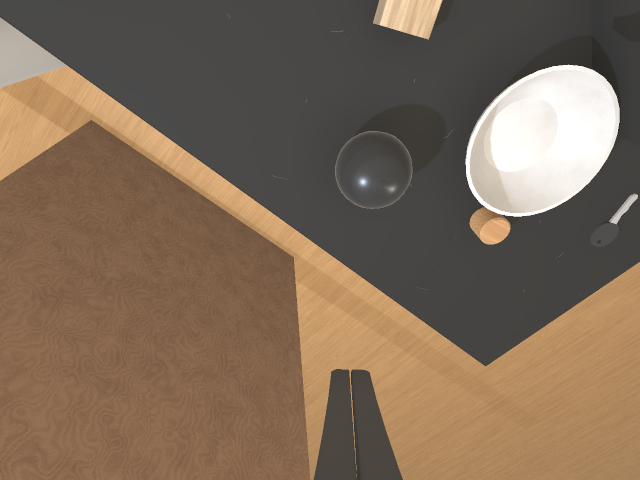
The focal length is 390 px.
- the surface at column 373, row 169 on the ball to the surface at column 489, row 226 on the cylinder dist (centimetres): 13.4
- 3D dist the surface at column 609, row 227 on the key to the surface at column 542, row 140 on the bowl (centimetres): 13
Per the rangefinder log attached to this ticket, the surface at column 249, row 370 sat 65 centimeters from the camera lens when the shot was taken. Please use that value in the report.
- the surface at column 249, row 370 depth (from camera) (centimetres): 65
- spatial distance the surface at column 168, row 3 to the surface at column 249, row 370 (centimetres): 54.8
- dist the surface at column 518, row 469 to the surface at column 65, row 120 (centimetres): 224
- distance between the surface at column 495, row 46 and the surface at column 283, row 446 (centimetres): 57.6
